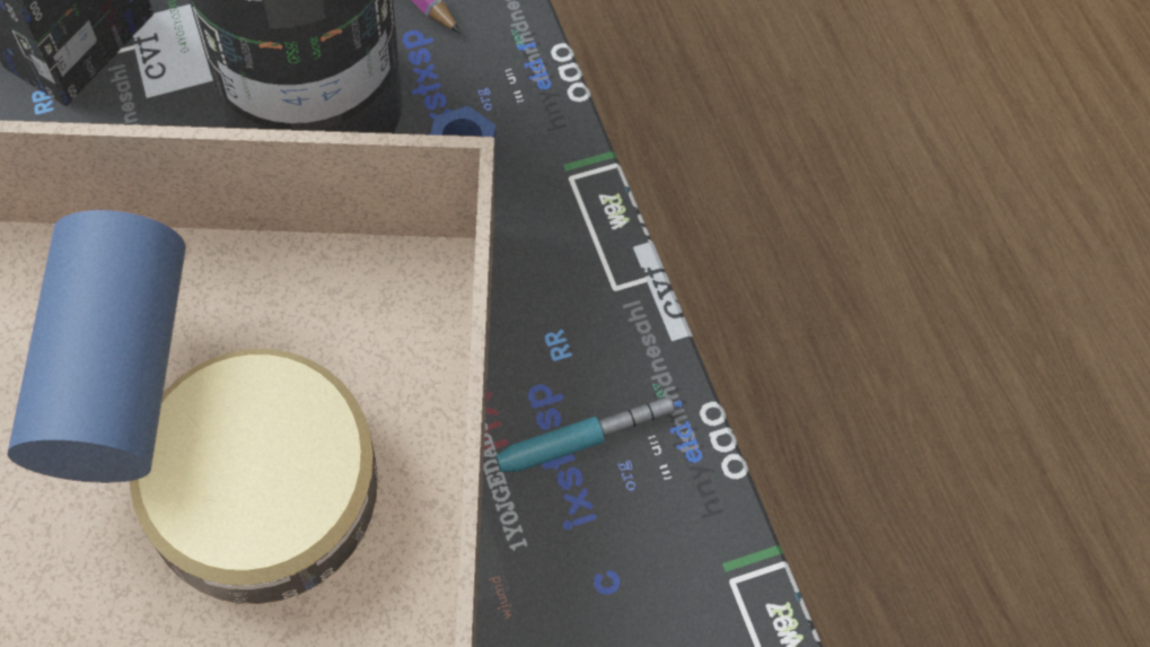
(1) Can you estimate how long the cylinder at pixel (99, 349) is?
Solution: About 3.6 inches.
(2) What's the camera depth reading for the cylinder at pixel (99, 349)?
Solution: 19.3 inches from the camera.
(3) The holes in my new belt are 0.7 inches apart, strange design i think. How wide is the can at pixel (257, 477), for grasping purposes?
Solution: About 3.1 inches across.
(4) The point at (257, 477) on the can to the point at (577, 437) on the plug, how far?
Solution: My estimate is 4.7 inches.
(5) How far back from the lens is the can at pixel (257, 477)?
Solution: Maybe 20.1 inches.
